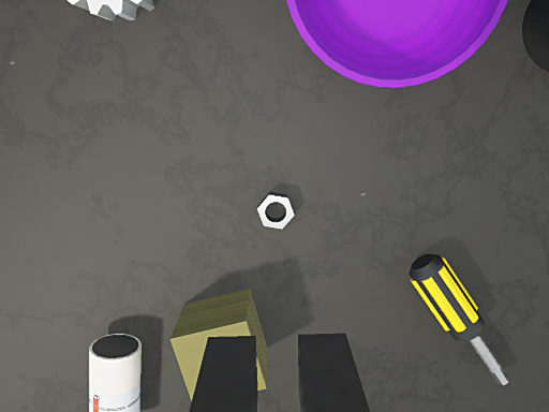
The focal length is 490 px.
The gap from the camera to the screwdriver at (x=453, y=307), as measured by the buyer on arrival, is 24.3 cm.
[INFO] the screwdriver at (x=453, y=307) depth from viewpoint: 24.3 cm.
